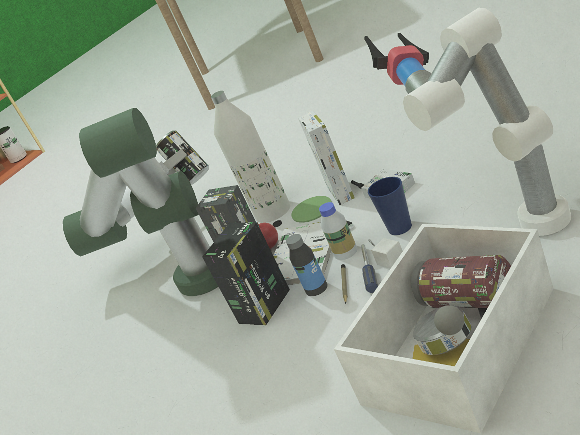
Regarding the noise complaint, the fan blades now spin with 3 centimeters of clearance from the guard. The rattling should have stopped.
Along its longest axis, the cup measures 11.5 centimeters.
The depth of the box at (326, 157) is 165.3 centimeters.
